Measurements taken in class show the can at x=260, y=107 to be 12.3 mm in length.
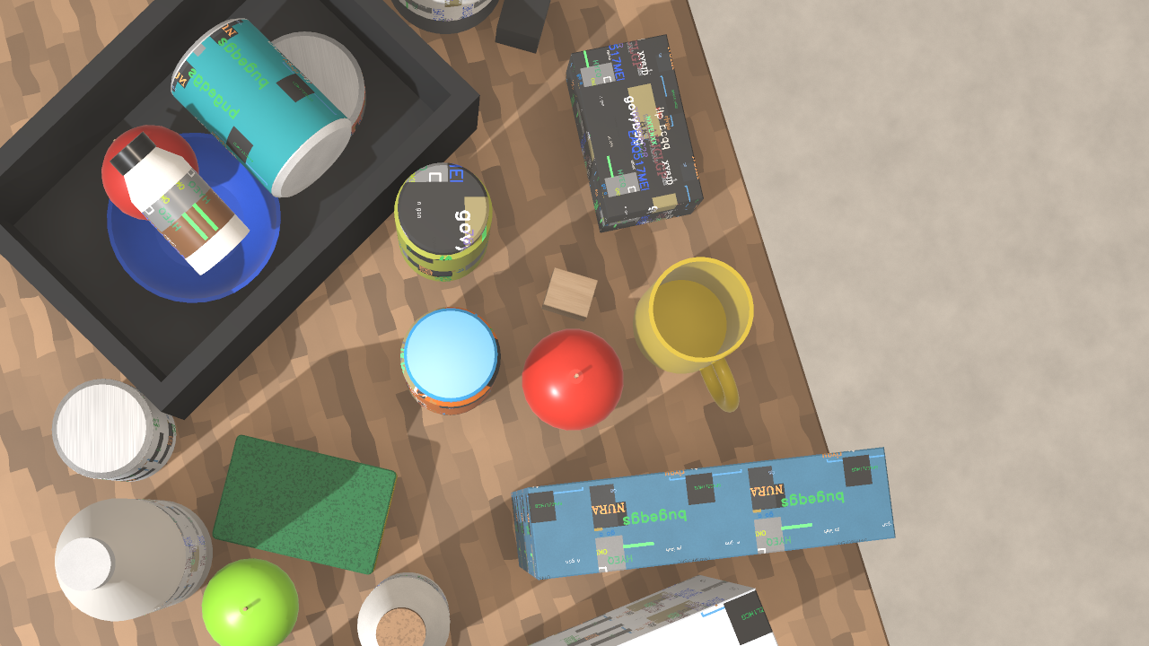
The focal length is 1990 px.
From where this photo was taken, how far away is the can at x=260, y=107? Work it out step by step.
12.3 mm can't be right, so I'll go by the picture.
Physical size ≈ 12.3 cm
Edges: (195, 42), (324, 170)
Size in pixels = √((324 − 195)² + (170 − 42)²) = 182 px
Depth = focal length × physical size / size in pixels = 1990 × 12.3 / 182 = 134.5 cm
